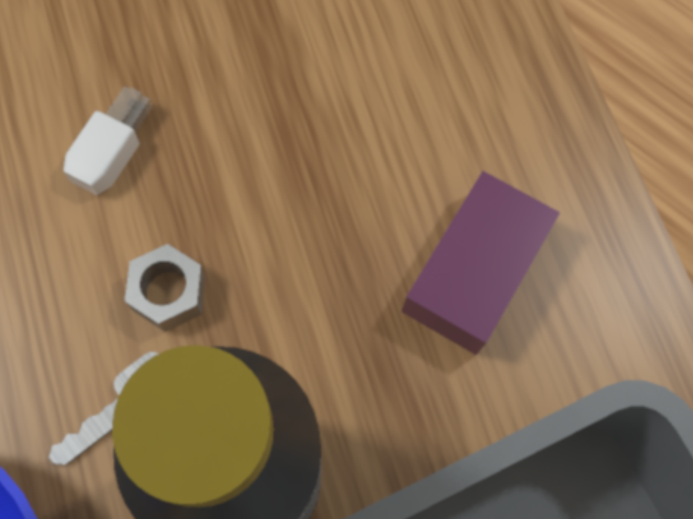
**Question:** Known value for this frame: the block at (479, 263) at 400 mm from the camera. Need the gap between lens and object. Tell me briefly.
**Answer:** The camera sees the block at (479, 263) at a depth of 400 mm.

